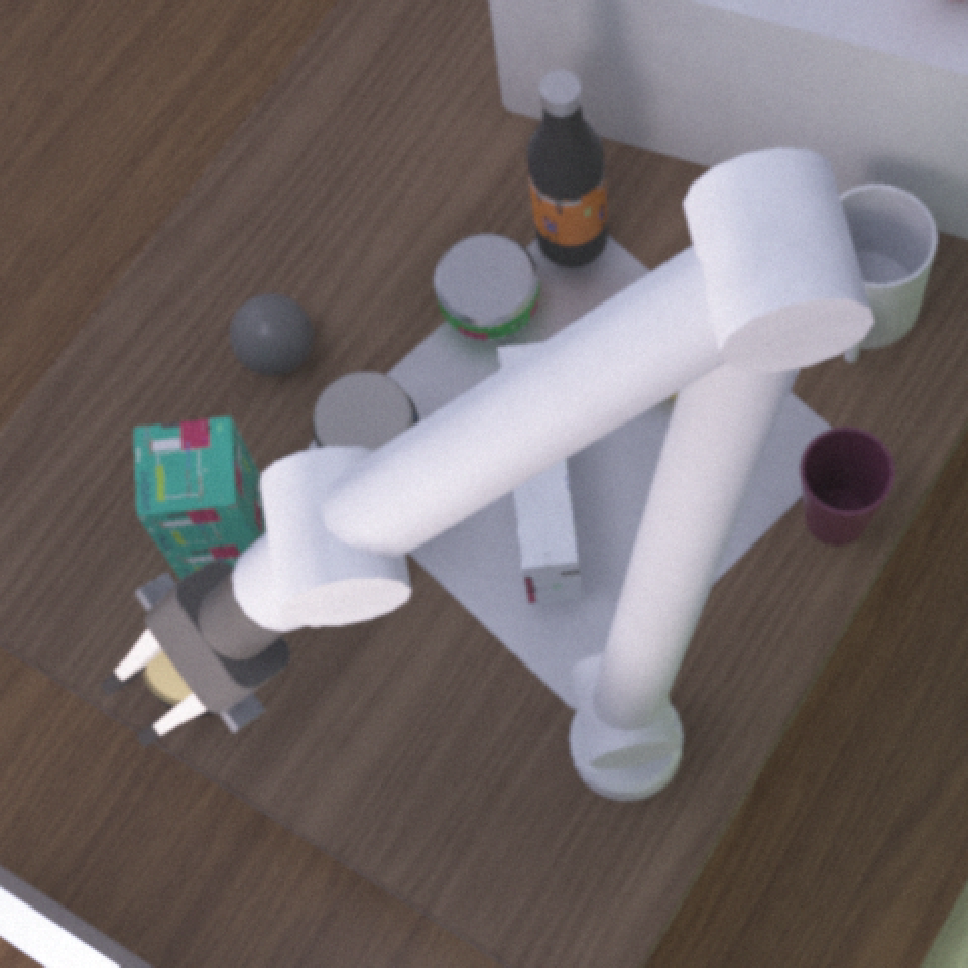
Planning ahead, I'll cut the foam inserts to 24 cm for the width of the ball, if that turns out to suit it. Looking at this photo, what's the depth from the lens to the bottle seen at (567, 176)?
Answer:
156 cm
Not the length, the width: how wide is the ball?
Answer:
6 cm
